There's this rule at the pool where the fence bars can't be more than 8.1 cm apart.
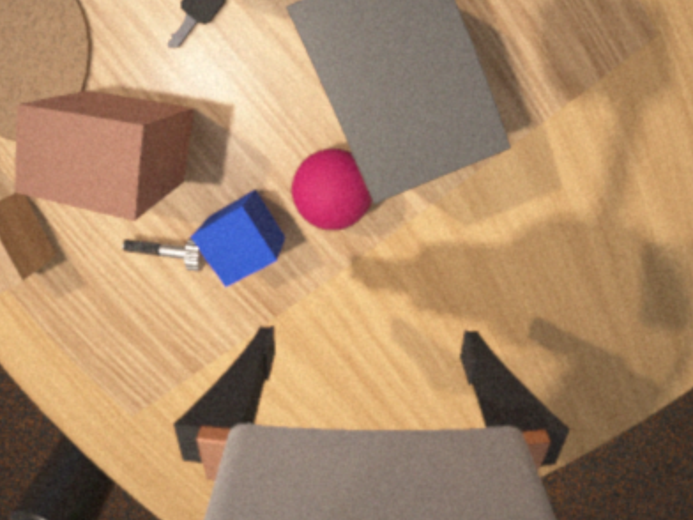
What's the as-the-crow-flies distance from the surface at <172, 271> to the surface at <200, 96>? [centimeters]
10.3 cm

